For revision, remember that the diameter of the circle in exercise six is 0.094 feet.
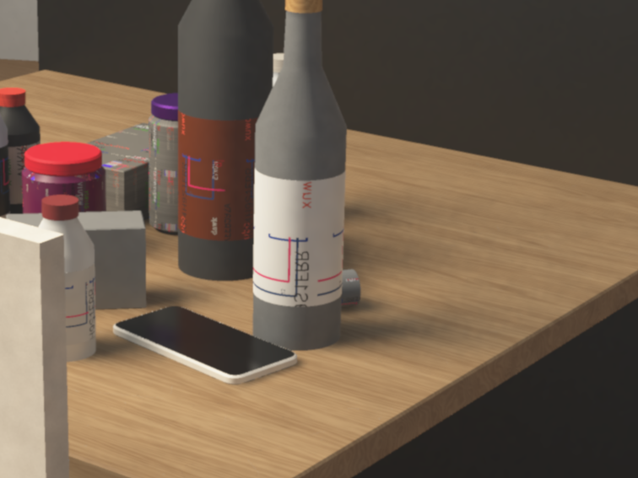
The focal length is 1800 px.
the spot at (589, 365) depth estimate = 6.9 feet
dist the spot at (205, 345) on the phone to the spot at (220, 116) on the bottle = 0.8 feet
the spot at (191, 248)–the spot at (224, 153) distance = 0.3 feet
